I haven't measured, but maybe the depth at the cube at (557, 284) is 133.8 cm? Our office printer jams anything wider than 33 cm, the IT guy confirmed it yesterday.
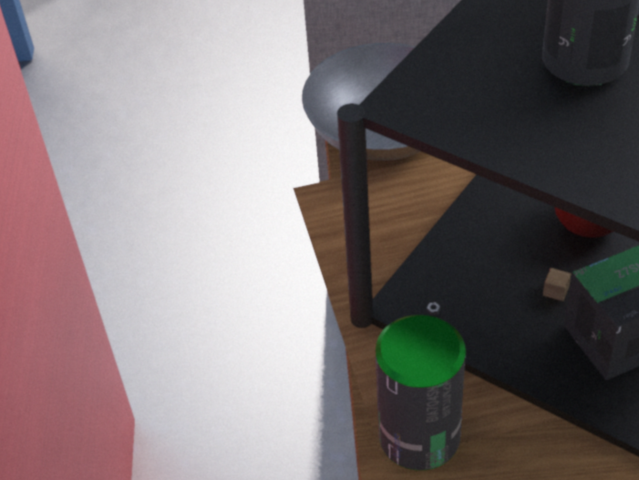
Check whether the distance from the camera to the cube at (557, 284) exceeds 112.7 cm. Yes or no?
no

